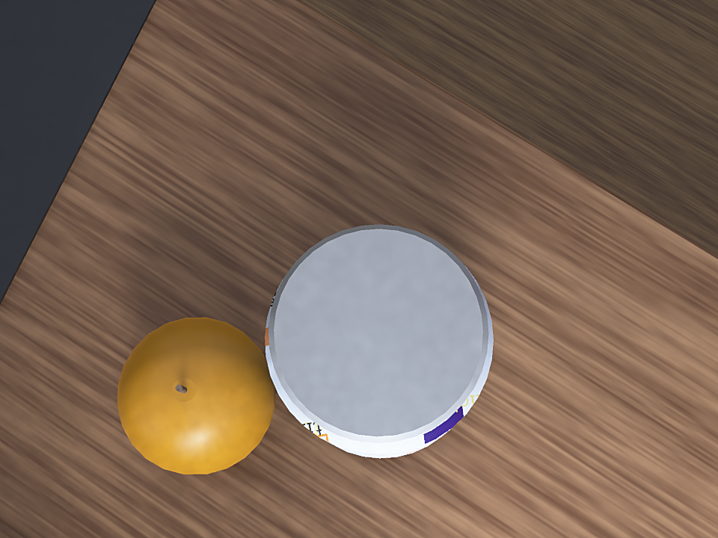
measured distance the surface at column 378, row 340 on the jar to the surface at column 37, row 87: 225 mm
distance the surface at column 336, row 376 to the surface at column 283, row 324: 25 mm
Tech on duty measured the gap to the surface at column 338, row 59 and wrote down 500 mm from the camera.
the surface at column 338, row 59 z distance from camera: 500 mm
